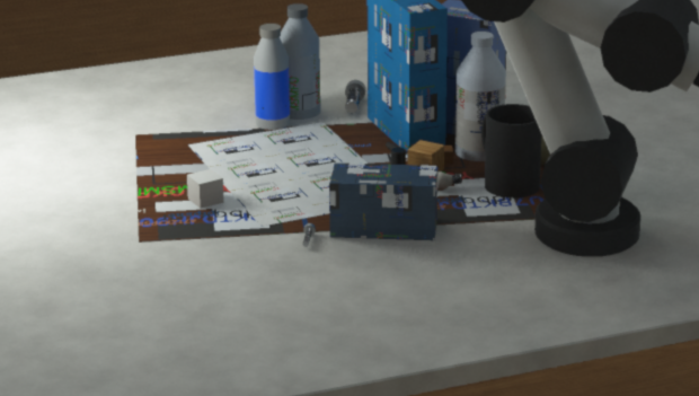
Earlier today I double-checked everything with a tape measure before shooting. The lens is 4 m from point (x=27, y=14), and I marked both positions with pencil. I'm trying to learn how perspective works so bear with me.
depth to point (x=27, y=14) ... 4 m
